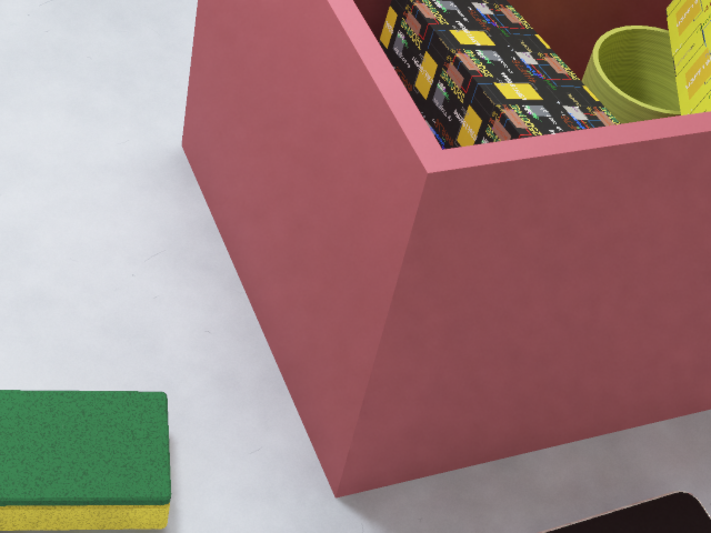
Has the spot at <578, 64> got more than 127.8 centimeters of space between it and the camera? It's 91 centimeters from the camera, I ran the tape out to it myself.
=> no
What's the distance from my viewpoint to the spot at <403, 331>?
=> around 61 centimeters
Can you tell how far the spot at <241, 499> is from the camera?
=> around 68.4 centimeters
